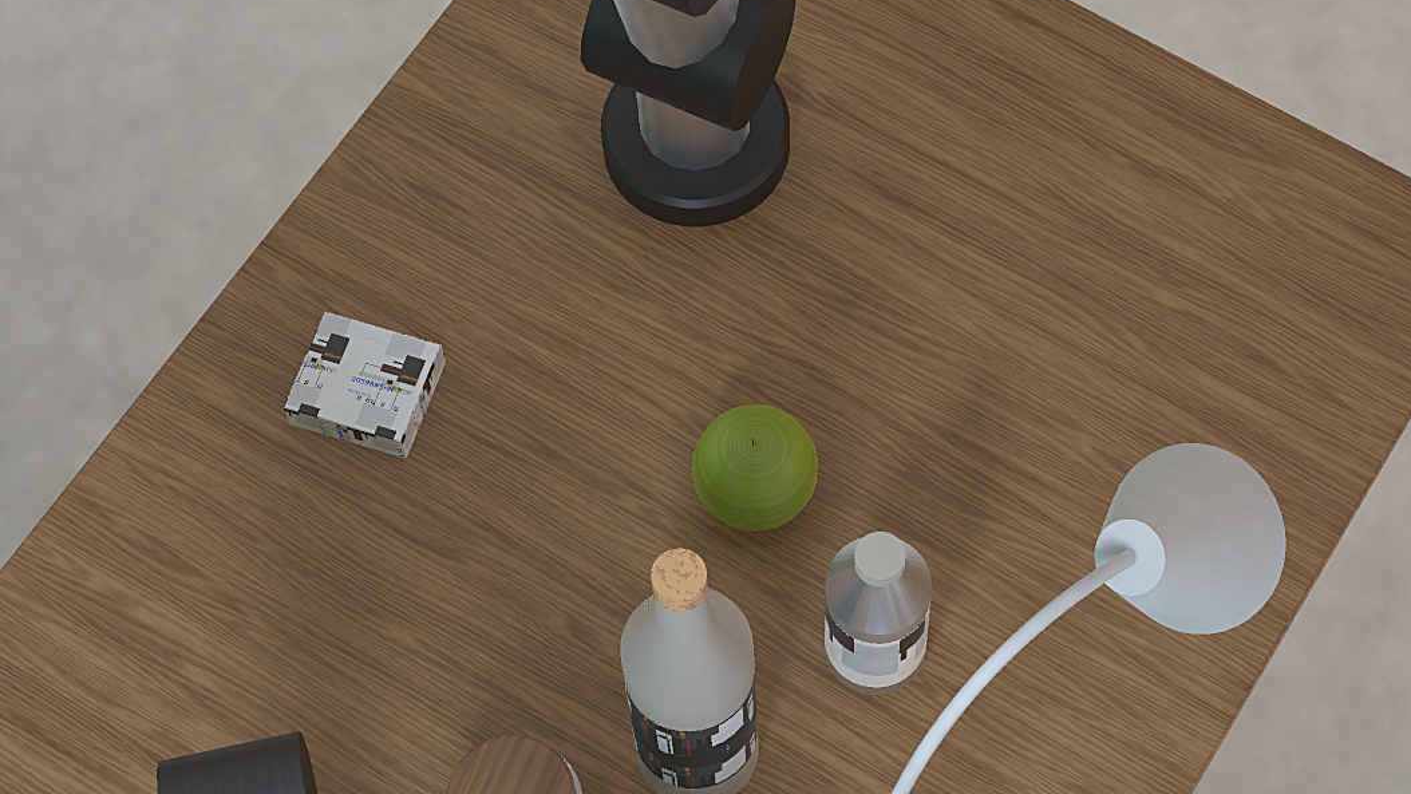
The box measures 0.09 m across.
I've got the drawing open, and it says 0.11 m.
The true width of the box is 0.11 m.
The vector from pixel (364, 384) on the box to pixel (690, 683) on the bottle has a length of 0.49 m.
